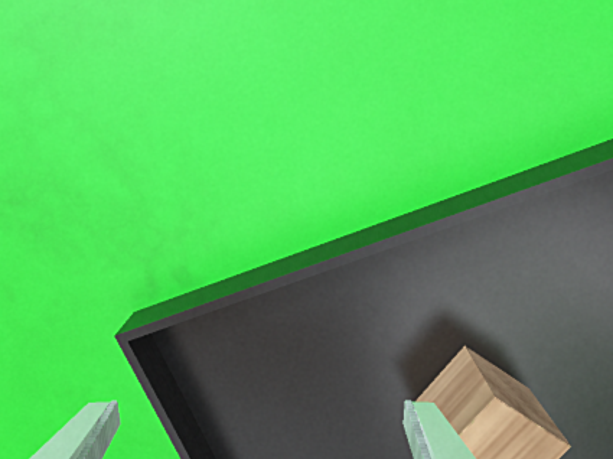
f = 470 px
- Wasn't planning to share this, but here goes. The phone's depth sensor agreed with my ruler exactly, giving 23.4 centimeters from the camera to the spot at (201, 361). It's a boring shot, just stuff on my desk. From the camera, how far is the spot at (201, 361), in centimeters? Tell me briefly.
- The z-distance from the camera to the spot at (201, 361) is 23.4 centimeters.
